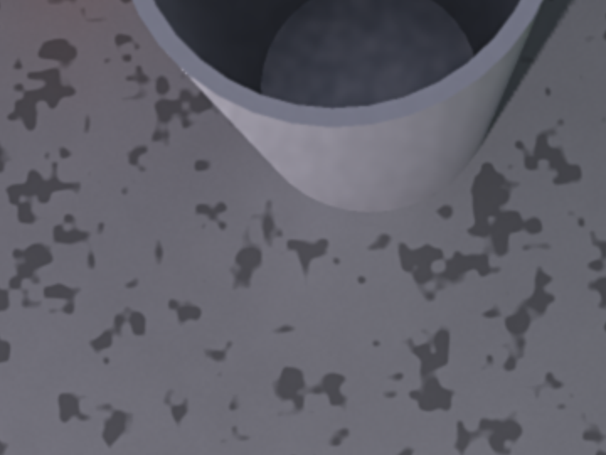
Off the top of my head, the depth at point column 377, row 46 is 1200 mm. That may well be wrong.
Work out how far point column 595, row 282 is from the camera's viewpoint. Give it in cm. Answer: 48.5 cm
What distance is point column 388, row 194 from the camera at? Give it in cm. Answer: 46.6 cm
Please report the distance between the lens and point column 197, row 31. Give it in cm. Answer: 43.1 cm
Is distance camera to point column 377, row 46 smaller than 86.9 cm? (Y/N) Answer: Y
